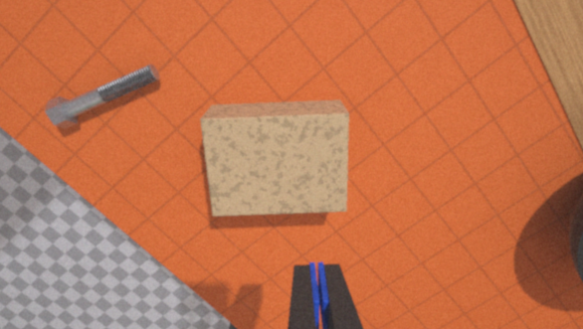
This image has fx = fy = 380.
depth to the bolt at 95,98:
0.222 meters
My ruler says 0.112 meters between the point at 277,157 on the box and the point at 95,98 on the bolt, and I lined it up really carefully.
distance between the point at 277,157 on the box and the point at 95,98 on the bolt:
0.112 meters
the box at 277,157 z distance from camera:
0.211 meters
